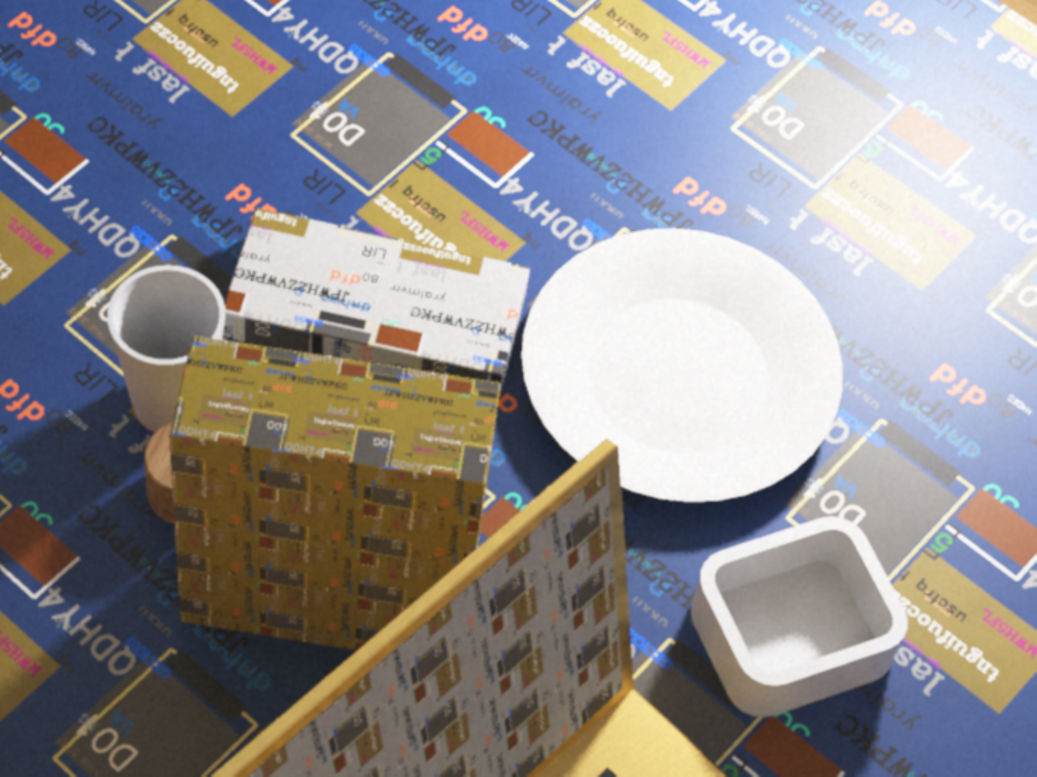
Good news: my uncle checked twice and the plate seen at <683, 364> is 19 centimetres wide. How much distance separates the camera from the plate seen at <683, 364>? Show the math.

True span ≈ 19.0 cm, as given
Edges: (523, 365), (841, 365)
Span in pixels = 841 − 523 = 318 px
Focal length ≈ 2680 px
Distance from the camera = focal length × true span / span in pixels = 2680 × 19.0 / 318 = 160.1 cm
